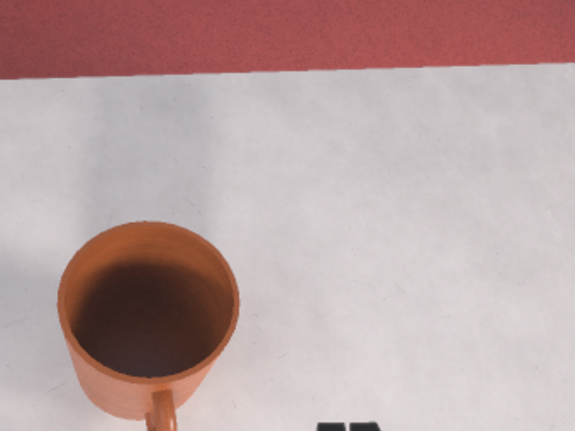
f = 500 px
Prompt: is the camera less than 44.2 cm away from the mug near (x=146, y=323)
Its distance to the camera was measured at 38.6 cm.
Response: yes

